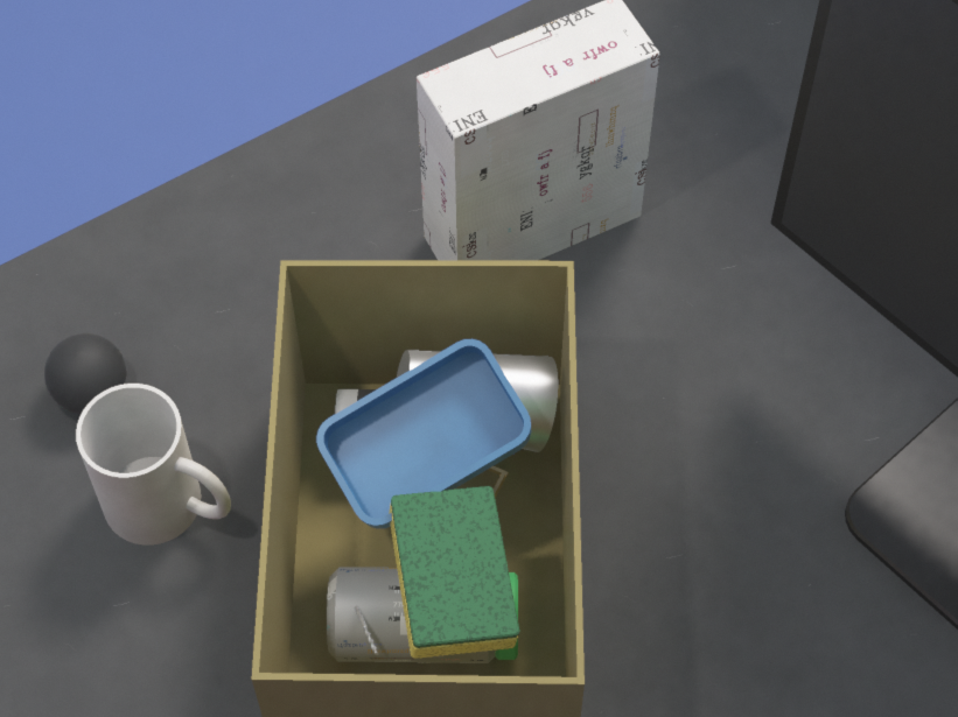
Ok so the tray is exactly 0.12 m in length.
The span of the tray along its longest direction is 0.12 m.
